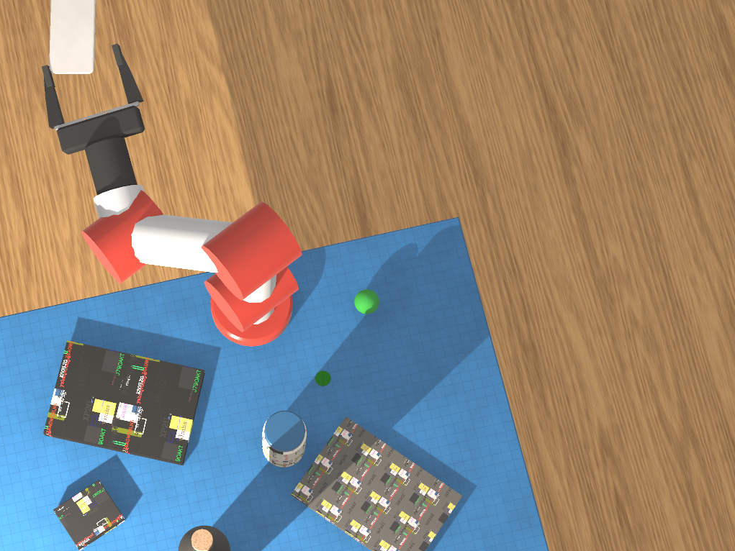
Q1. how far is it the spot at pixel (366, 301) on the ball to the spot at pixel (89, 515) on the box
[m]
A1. roughly 0.55 meters

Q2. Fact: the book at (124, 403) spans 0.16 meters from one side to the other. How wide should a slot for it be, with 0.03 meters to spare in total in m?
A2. 0.19 meters

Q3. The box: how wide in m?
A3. roughly 0.09 meters

